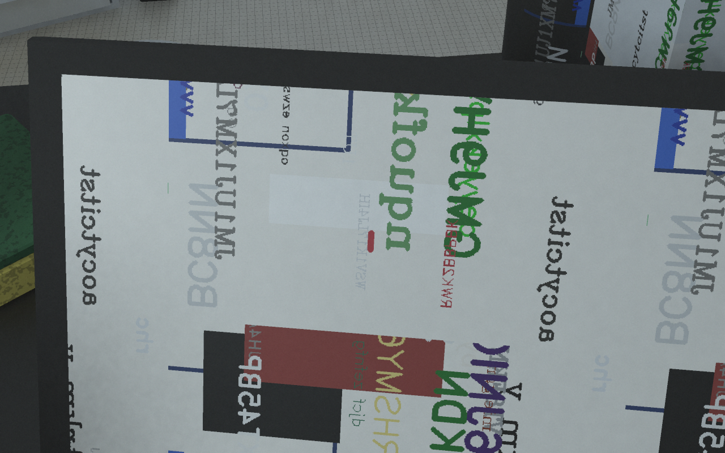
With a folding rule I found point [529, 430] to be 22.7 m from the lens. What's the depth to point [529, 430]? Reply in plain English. That 22.7 m doesn't fit this picture. I'd estimate 22.7 centimeters.
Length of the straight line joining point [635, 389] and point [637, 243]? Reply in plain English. Roughly 3.8 centimeters in a straight line.
